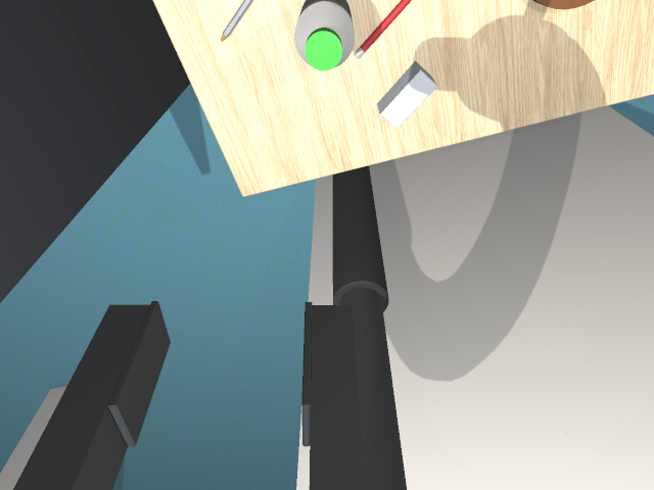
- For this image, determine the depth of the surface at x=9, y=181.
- Looks like 64.6 centimeters.
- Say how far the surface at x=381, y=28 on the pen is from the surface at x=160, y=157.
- About 130 centimeters.
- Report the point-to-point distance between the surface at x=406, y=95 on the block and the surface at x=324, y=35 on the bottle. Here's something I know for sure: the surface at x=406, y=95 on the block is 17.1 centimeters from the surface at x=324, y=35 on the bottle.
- The stated value is 17.1 centimeters.
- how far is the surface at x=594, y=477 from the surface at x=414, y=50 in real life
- I get 53.5 centimeters.
